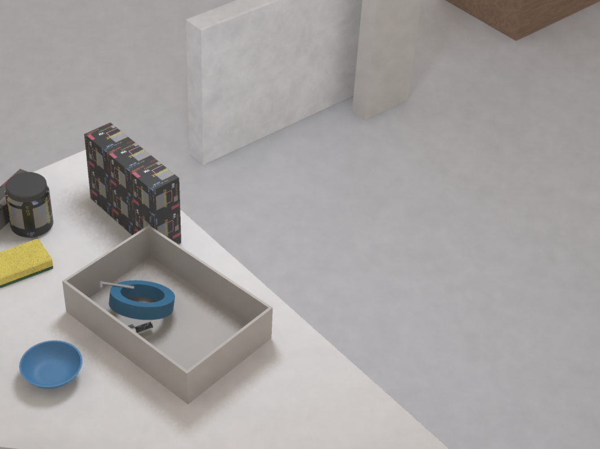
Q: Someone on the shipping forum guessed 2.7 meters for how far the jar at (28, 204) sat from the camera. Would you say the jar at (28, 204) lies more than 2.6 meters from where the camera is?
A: No
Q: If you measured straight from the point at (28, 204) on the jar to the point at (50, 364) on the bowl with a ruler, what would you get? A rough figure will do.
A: 0.3 meters
